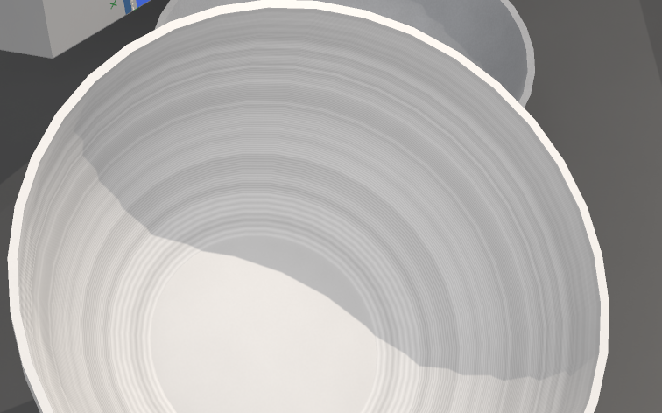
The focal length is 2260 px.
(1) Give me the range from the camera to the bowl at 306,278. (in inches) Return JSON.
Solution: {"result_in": 31.6}
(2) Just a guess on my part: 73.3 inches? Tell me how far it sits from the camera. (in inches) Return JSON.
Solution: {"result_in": 31.6}
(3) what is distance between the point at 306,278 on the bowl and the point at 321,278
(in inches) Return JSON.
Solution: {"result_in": 0.2}
